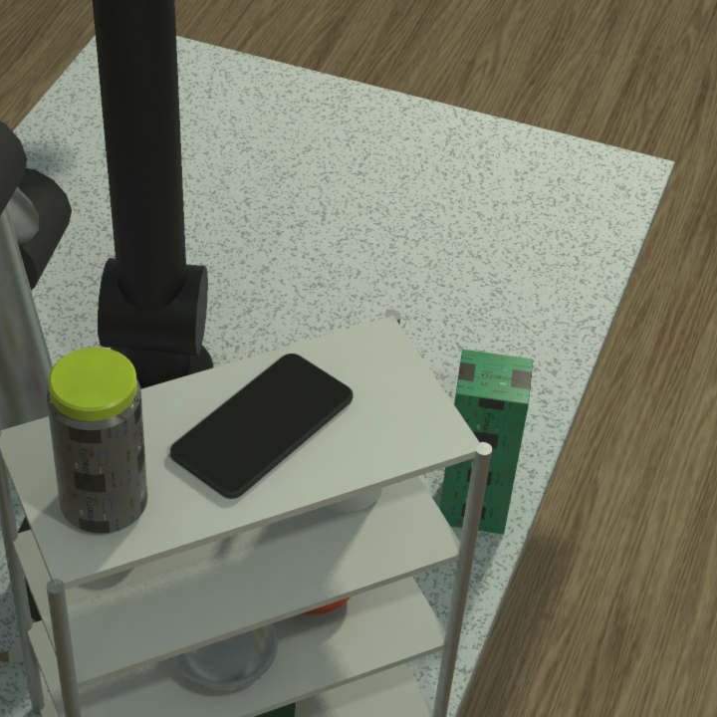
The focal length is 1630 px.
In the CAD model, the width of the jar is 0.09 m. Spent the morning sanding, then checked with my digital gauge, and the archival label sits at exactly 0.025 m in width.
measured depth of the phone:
1.75 m.
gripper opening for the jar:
0.09 m.
